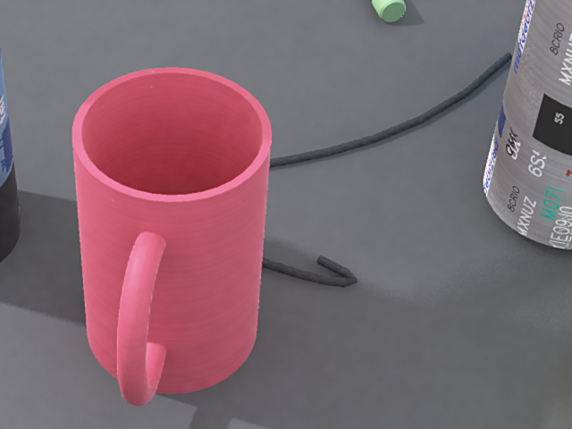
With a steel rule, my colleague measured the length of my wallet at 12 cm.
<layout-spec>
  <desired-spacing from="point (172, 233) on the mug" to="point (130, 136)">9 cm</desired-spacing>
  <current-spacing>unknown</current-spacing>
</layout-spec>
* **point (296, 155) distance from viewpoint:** 59 cm.
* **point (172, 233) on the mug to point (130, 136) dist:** 6 cm.
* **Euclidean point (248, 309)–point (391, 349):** 7 cm.
